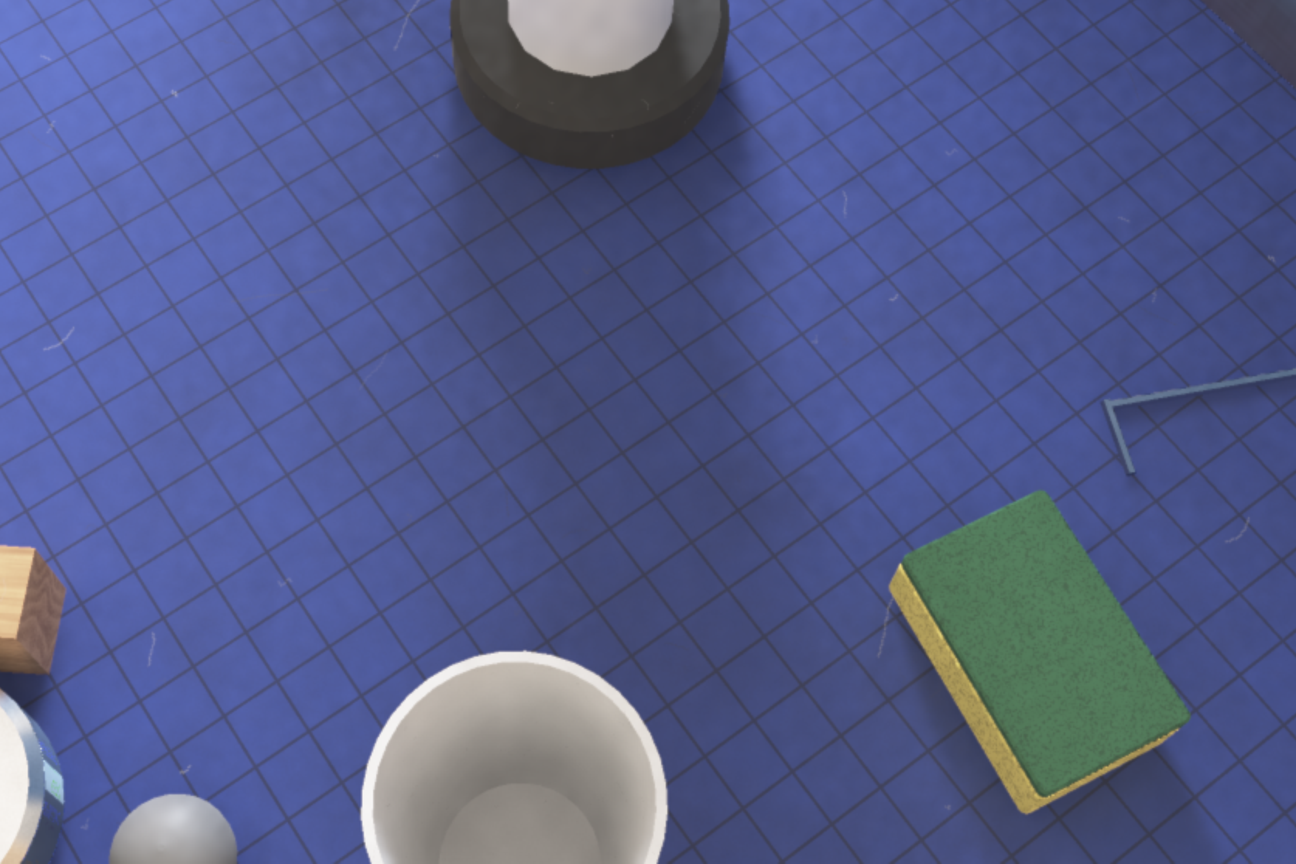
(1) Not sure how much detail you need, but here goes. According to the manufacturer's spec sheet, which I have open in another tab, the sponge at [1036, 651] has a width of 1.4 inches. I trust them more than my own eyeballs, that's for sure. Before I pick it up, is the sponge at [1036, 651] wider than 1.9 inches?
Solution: No
